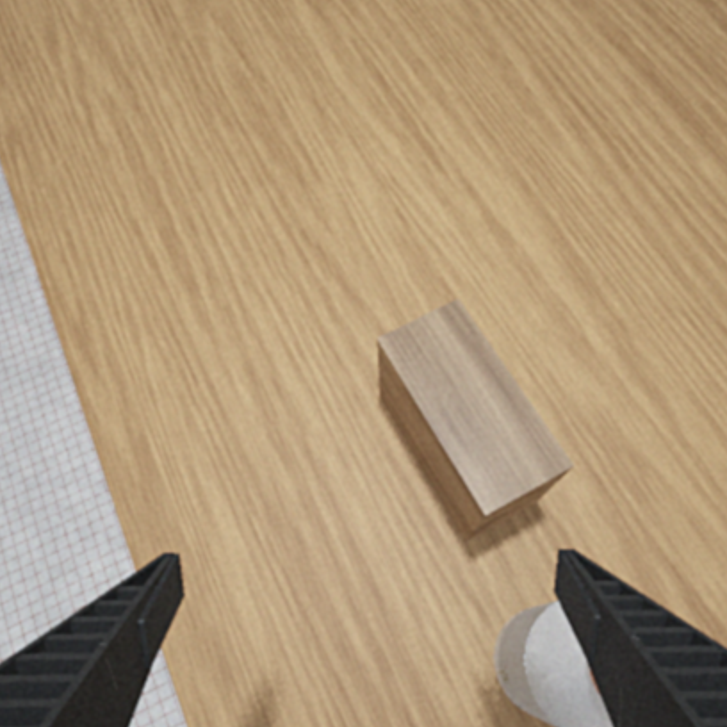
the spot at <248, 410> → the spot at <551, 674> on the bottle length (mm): 243
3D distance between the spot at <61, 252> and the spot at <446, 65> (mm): 346
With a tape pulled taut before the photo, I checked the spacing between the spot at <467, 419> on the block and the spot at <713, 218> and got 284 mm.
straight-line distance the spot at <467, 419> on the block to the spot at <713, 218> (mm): 284
